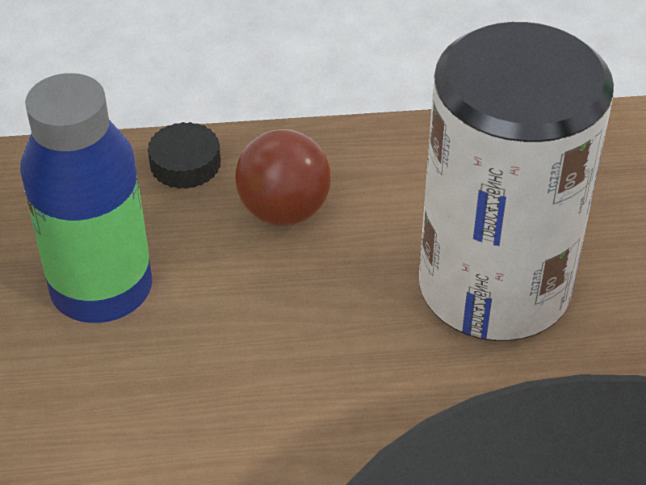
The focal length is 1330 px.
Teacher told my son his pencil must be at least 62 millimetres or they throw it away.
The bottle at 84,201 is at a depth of 513 millimetres.
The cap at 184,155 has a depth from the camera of 619 millimetres.
